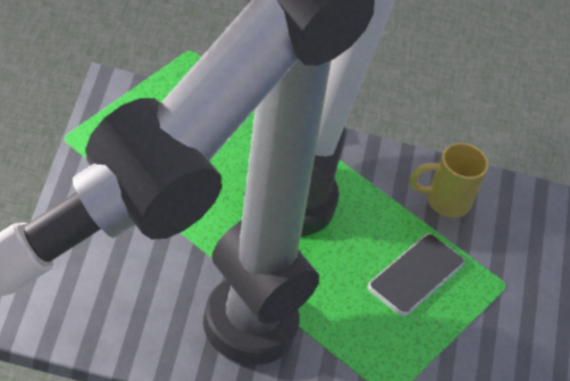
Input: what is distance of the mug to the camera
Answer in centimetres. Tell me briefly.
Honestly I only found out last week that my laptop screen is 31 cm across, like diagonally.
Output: I'd estimate 211 cm.
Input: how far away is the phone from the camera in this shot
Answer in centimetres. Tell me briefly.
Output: 208 cm from the camera.
